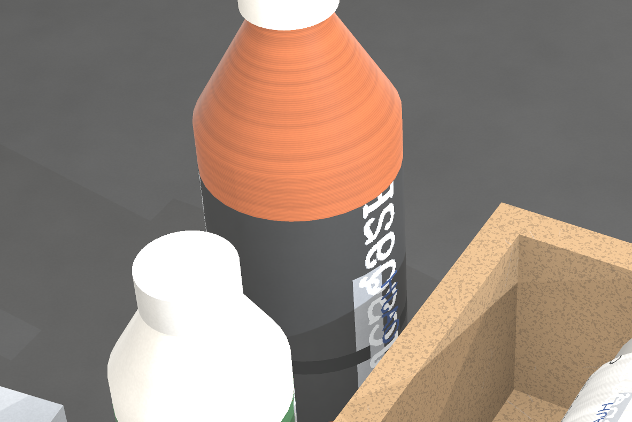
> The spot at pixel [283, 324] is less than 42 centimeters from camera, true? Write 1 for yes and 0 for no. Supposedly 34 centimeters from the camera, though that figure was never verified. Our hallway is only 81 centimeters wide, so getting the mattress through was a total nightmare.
0
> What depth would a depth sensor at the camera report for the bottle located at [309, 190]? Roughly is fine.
49 centimeters
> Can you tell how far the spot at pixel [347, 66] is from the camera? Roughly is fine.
49 centimeters
